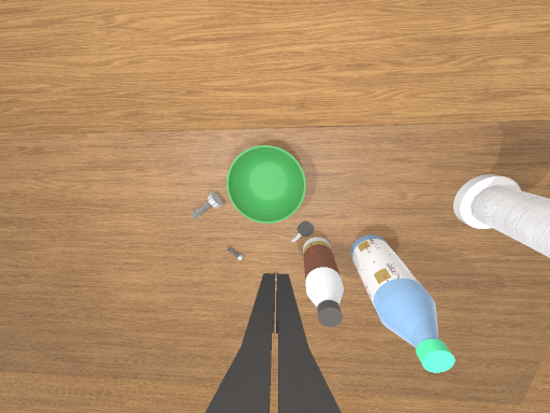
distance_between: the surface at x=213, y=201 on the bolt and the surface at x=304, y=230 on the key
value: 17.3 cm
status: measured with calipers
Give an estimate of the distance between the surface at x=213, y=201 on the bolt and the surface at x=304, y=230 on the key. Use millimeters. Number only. 173
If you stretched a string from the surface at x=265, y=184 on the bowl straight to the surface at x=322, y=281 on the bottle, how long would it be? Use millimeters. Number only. 185
